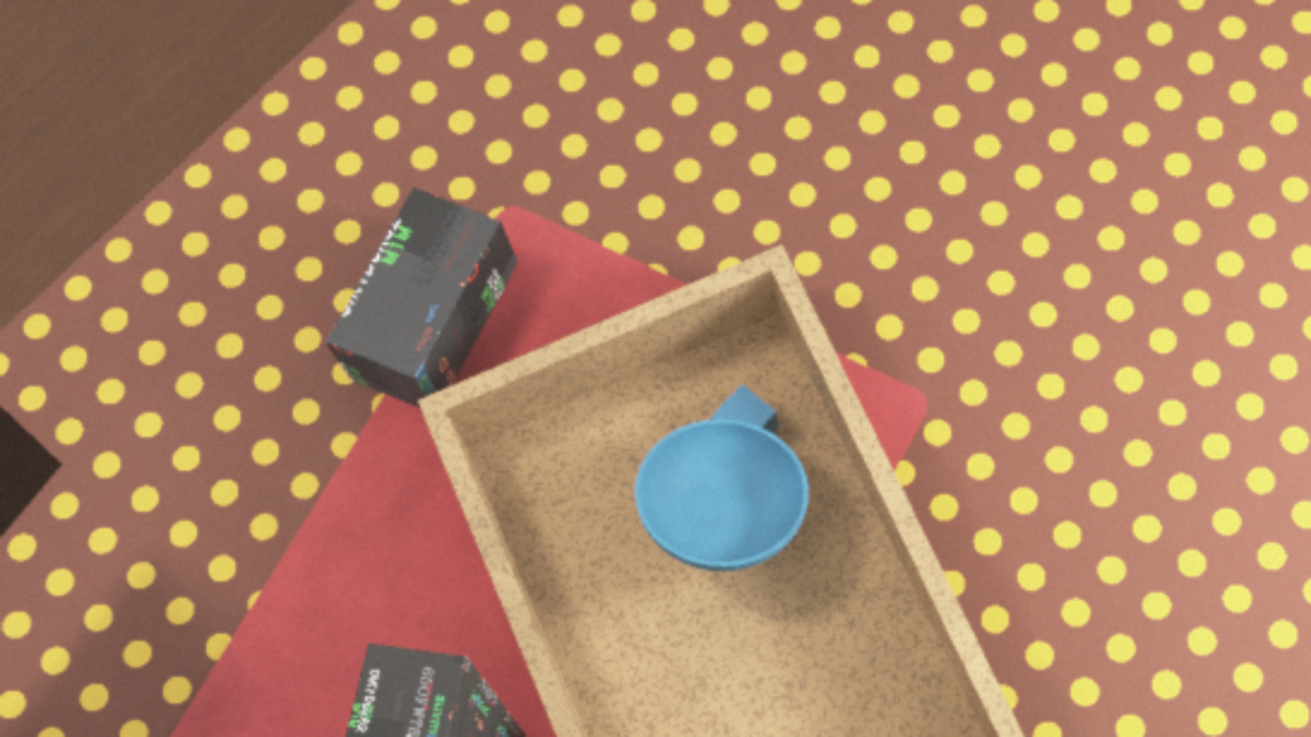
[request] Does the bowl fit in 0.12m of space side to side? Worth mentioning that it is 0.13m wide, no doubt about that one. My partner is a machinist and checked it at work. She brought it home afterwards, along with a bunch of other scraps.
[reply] no
